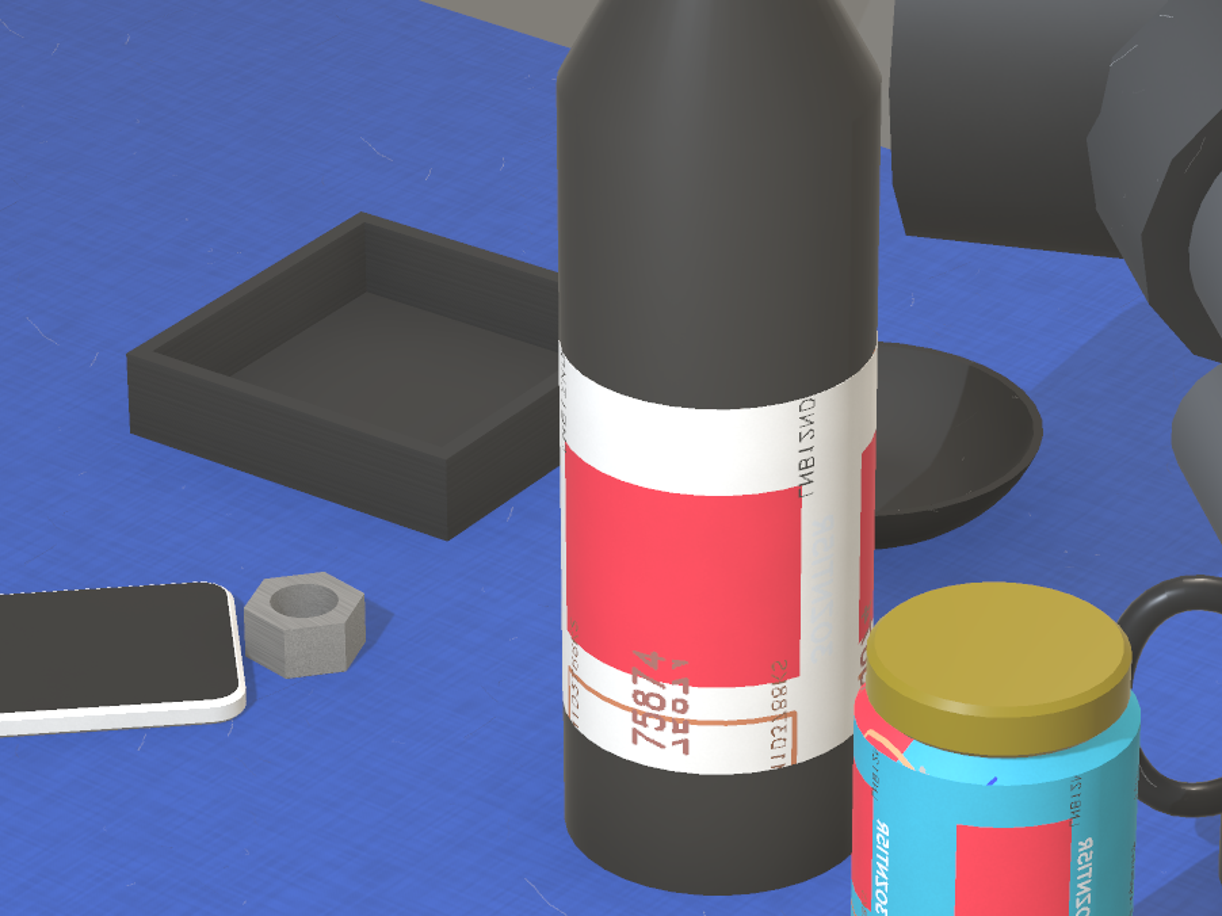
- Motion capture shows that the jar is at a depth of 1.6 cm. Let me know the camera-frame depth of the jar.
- It looks closer to 1.6m, so I'd double-check that 1.6 cm.
